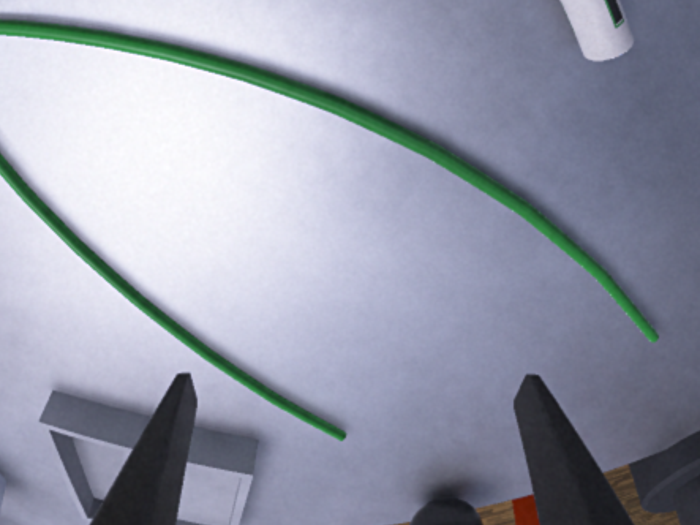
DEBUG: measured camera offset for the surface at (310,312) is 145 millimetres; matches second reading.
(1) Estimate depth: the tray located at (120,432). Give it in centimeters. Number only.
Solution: 17.5
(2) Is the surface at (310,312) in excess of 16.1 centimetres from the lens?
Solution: nope
